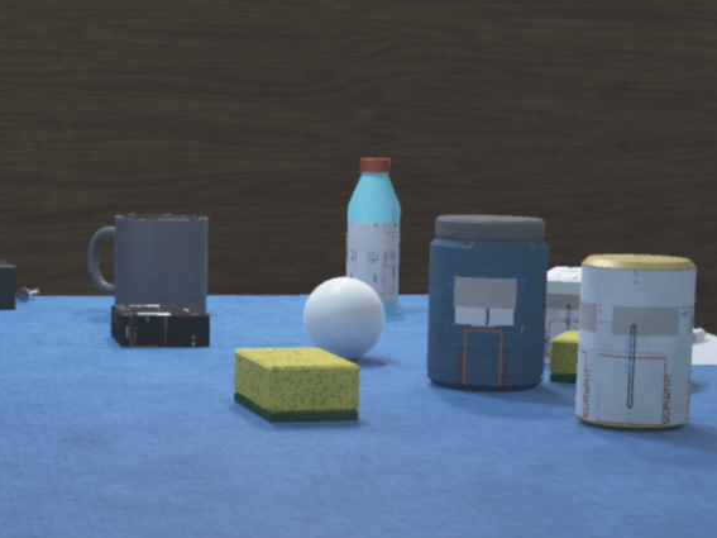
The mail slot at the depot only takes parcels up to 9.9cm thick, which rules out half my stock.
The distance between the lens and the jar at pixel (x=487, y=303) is 139.6cm.
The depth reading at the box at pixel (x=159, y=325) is 161.8cm.
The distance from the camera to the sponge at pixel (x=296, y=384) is 124.8cm.
